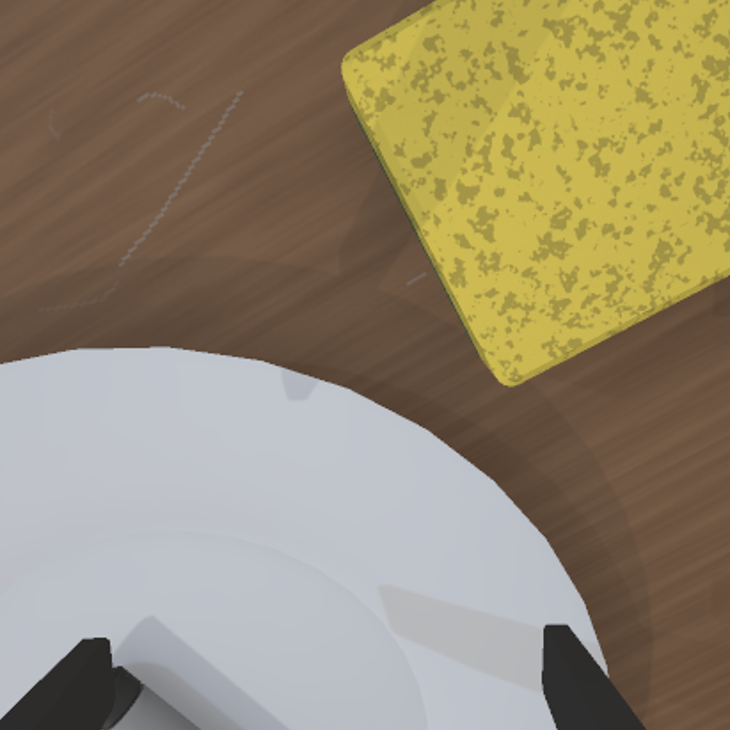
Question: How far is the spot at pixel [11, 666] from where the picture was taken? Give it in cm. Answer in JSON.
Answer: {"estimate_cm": 17}

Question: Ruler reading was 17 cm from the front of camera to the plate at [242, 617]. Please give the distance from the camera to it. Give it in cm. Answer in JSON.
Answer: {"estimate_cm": 17}

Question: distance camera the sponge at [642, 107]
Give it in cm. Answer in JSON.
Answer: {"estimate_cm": 12}

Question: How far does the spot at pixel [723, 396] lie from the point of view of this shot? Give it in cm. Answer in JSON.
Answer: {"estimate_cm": 16}

